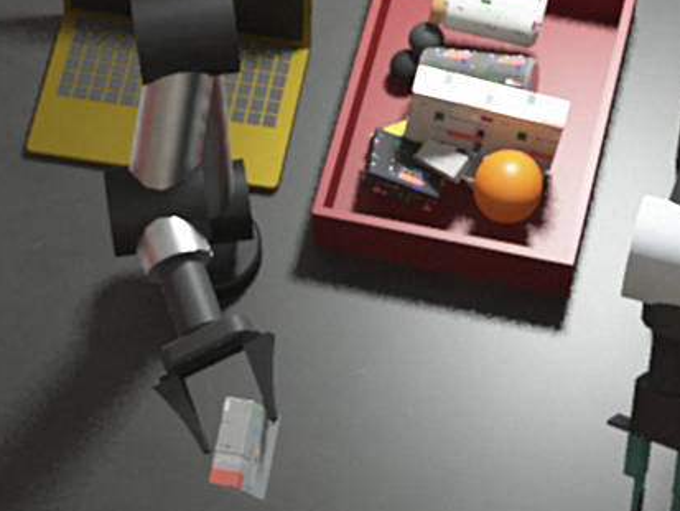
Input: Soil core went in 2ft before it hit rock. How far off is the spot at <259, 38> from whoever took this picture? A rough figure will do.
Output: Its depth is about 12ft.
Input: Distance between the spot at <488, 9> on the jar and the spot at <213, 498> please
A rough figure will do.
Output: Roughly 2ft.
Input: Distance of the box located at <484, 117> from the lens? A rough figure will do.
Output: Depth: 11ft.
